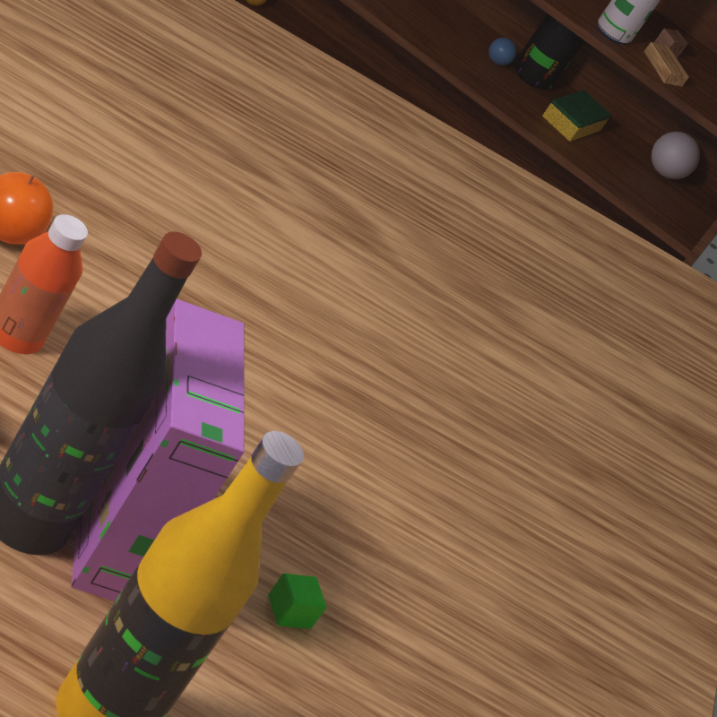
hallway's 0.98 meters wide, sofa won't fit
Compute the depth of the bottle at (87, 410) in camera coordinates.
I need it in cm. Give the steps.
Real span ≈ 7.5 cm
Opposite edges: (54, 364), (142, 417)
Span in the image = √((142 − 54)² + (417 − 364)²) = 103 px
Focal length ≈ 2130 px
Distance = focal length × real span / span in the image = 2130 × 7.5 / 103 = 155.1 cm
